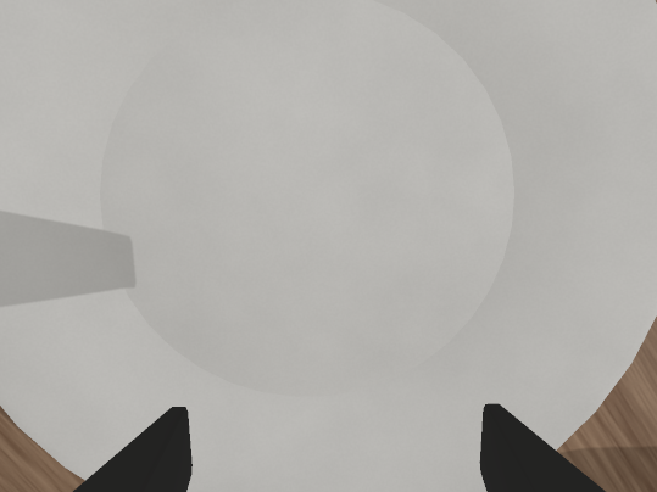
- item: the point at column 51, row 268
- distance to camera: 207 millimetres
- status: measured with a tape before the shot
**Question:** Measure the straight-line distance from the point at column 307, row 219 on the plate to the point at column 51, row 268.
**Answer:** about 81 millimetres

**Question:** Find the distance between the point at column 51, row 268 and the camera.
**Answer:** 207 millimetres

